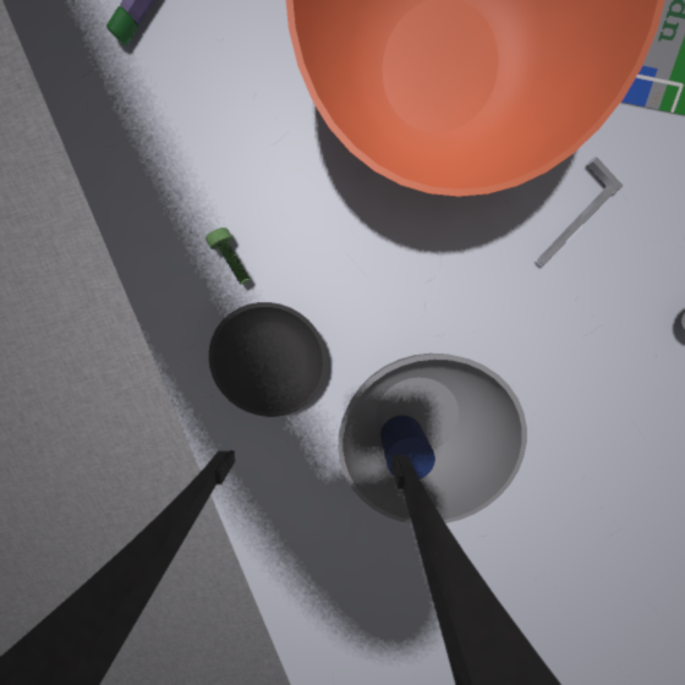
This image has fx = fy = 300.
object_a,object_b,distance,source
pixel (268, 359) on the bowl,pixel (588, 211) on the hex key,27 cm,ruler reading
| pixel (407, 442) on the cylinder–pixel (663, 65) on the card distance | 31.7 cm. |
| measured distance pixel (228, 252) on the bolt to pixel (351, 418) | 15.7 cm. |
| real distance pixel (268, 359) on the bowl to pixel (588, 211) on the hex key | 27 cm. |
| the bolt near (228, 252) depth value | 22.3 cm. |
